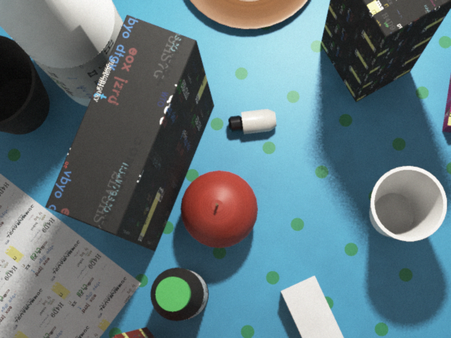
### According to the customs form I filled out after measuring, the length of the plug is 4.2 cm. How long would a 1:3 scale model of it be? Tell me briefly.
It works out to 1.4 cm.

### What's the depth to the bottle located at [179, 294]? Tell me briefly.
66.2 cm from the camera.

